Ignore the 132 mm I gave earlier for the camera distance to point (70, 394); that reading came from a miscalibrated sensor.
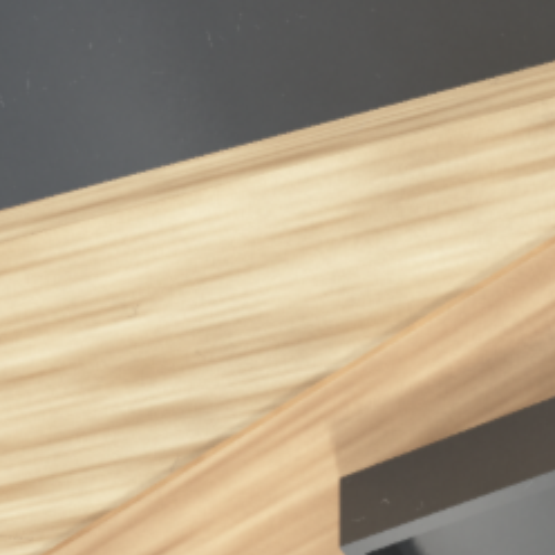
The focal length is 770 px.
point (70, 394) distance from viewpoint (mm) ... 183
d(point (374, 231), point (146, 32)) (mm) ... 841
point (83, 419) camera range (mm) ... 186
